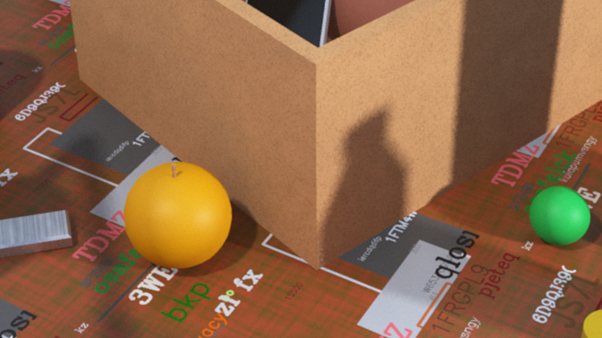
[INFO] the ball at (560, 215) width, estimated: 39 mm
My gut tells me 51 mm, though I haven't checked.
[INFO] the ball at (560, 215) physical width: 39 mm
